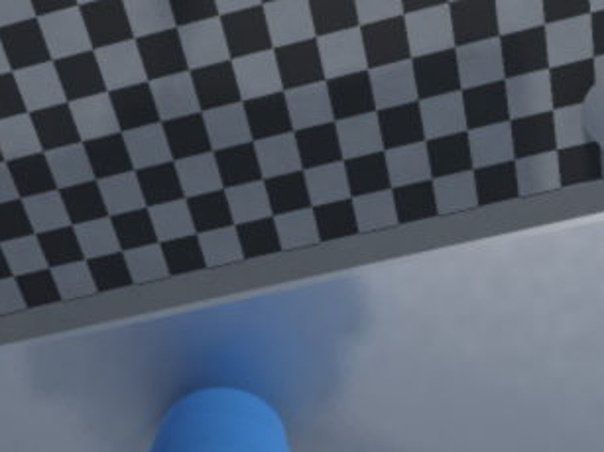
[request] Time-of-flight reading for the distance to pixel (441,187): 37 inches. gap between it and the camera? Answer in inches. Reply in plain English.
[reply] That's given as 37 inches.
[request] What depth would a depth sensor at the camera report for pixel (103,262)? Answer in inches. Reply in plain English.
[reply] That's 37.9 inches.
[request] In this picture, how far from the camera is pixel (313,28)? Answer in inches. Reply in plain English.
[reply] 34.3 inches from the camera.
